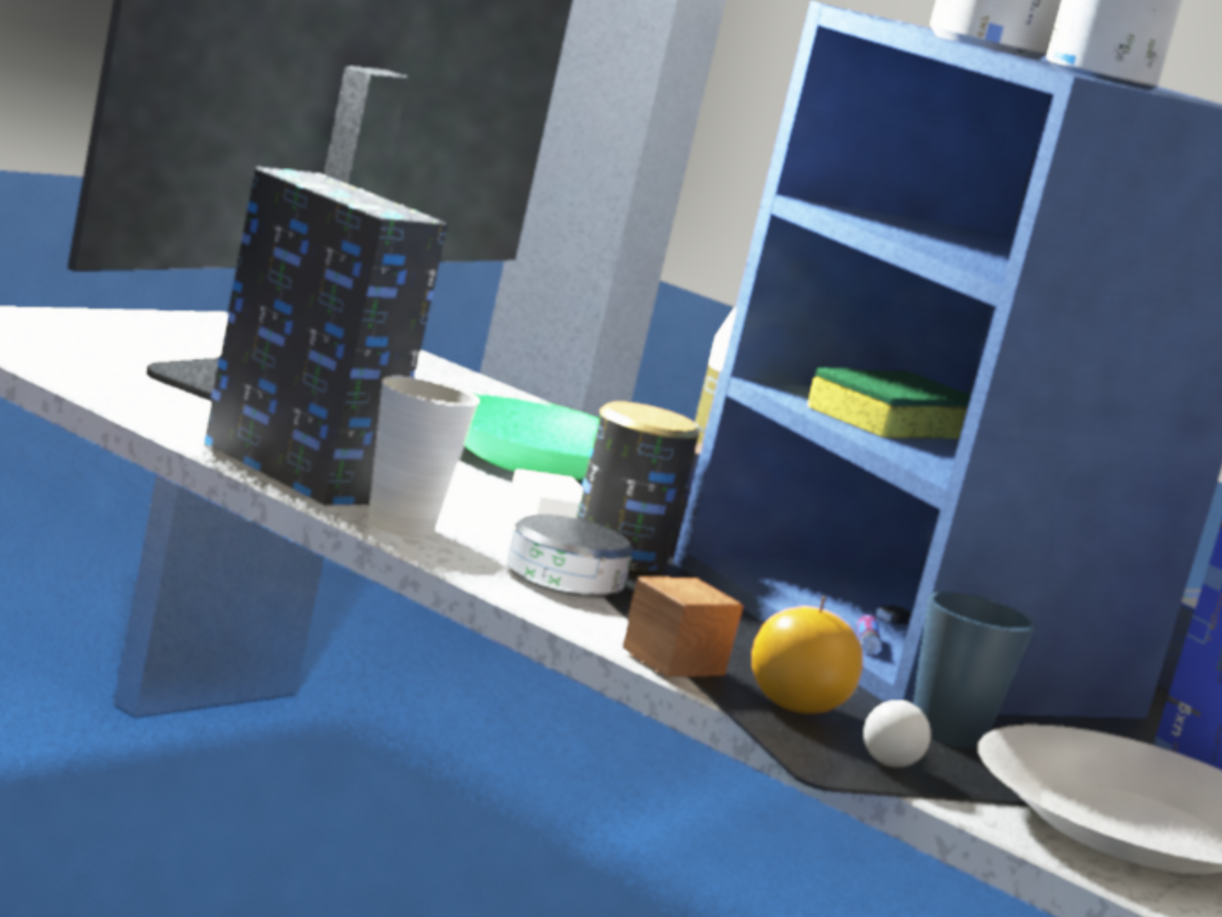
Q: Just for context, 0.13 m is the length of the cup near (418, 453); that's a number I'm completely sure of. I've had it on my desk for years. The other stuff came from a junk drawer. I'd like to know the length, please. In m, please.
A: It's 0.13 m long.
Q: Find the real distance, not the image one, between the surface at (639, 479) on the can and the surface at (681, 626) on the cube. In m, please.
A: Straight line: 0.25 m.
